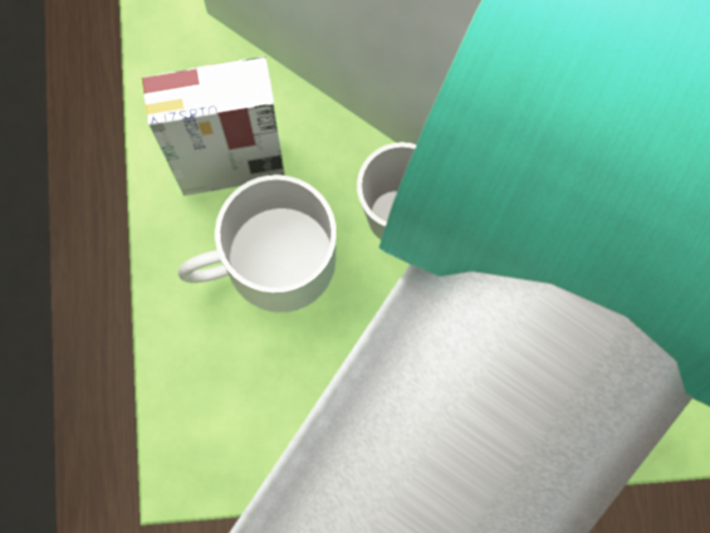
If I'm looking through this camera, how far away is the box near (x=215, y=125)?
approx. 30.2 inches
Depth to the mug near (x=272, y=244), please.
approx. 35.5 inches
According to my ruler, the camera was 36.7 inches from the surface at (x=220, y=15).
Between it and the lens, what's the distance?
36.7 inches
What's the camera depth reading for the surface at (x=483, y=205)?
approx. 9.9 inches
